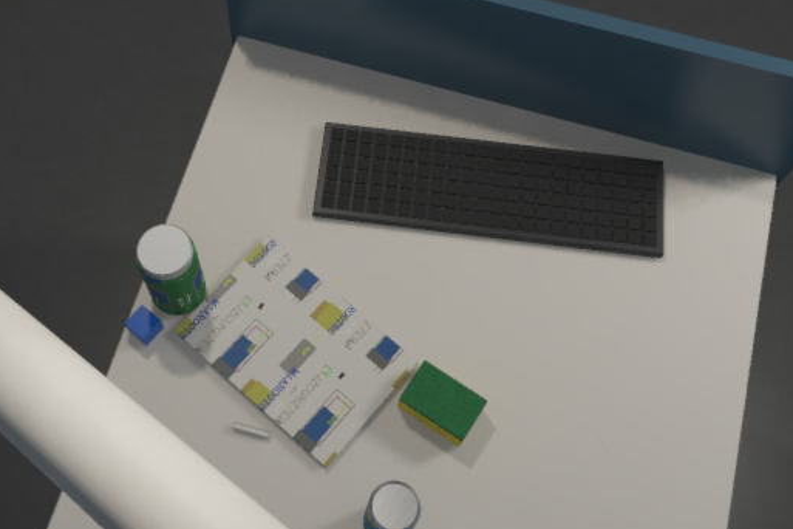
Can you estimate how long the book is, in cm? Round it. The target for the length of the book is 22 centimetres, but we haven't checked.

24 centimetres

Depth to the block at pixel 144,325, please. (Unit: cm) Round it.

125 centimetres

